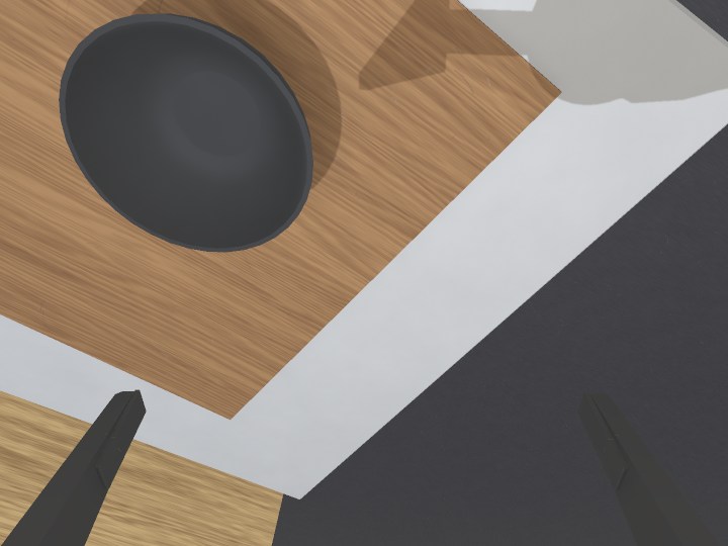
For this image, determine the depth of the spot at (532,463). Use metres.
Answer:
2.145 meters
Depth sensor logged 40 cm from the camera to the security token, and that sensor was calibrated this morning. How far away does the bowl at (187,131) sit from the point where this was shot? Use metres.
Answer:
0.307 meters
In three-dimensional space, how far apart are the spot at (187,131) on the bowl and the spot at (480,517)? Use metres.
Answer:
2.616 meters
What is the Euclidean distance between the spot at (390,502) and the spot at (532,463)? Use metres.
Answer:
0.738 meters
